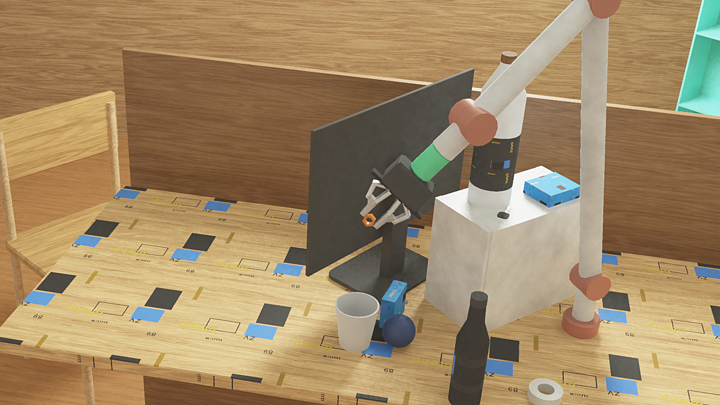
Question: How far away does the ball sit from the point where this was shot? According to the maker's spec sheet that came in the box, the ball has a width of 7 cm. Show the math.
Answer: Physical size ≈ 7.0 cm, as given
Edges: (382, 330), (415, 330)
Apparent size = 415 - 382 = 33 px
Focal length ≈ 920 px
Distance = focal length · physical size / apparent size = 920 · 7.0 / 33 = 195.2 cm
